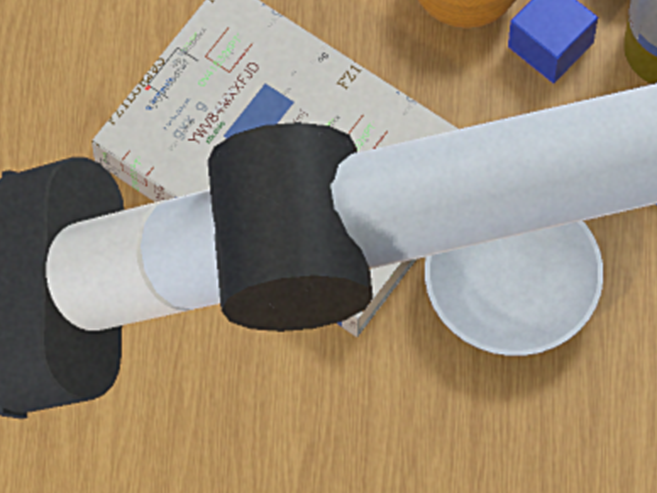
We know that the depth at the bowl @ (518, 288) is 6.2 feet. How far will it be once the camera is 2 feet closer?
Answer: That comes to 4.2 feet.
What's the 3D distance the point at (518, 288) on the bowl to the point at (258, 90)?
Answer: It comes to 0.6 feet.
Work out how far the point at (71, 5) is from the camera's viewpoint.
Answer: Depth: 6.5 feet.
